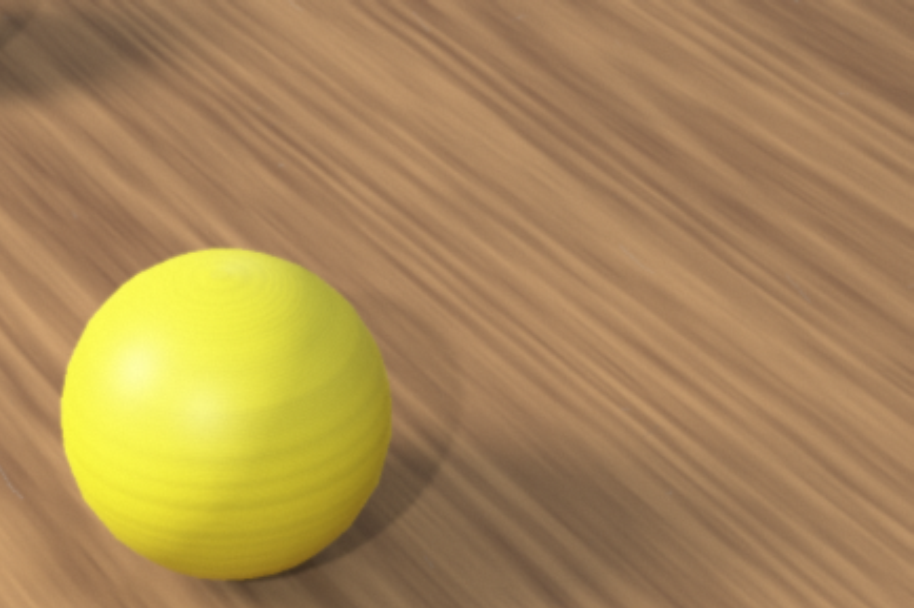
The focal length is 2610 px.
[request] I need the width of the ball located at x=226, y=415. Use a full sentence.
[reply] The true width of the ball located at x=226, y=415 is 6.5 centimeters.
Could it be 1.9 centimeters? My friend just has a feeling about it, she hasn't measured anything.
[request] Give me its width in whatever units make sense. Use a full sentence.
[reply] The width of the ball located at x=226, y=415 is 6.5 centimeters.
